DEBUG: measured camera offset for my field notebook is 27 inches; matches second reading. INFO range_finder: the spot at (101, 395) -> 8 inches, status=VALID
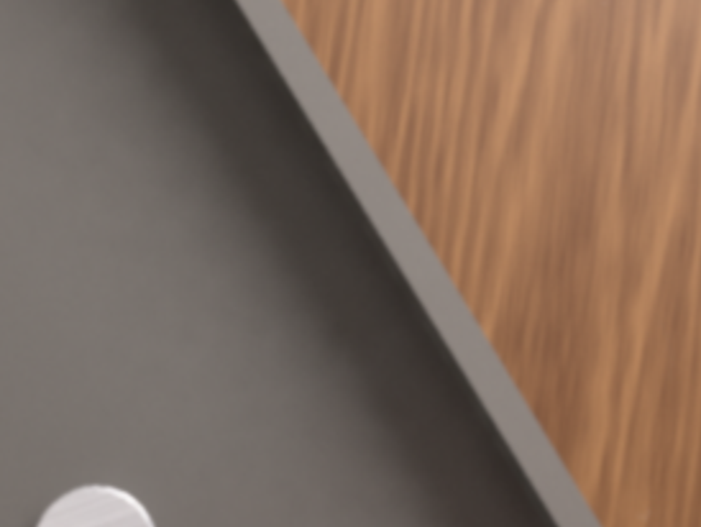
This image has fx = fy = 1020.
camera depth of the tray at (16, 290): 8 inches
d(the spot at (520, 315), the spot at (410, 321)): 1 inch
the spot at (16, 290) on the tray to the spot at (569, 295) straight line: 4 inches
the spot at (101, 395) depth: 8 inches
